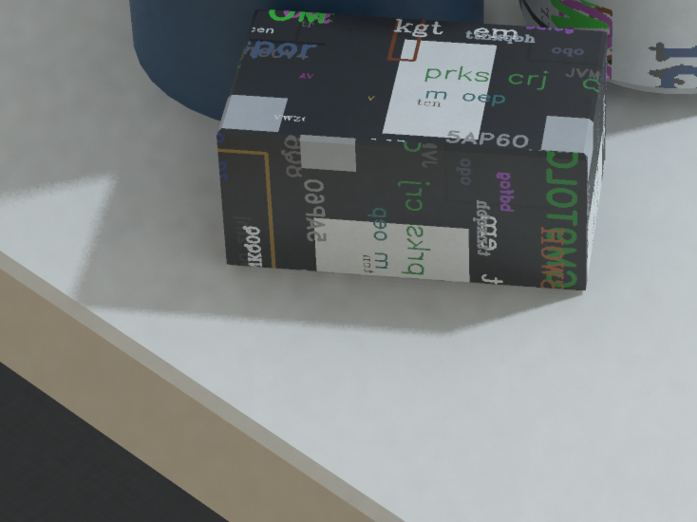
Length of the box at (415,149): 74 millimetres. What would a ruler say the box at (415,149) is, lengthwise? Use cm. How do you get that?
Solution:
Real size = 7.4 cm (given)
So the length is 7.4 cm.
